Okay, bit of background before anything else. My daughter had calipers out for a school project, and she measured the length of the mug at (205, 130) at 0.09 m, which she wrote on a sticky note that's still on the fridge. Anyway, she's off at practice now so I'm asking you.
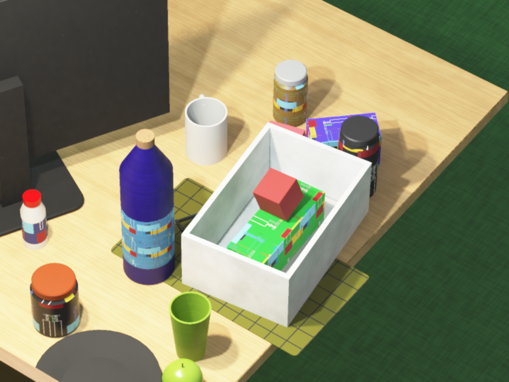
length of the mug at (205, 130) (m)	0.09
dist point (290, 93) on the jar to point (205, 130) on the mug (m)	0.13
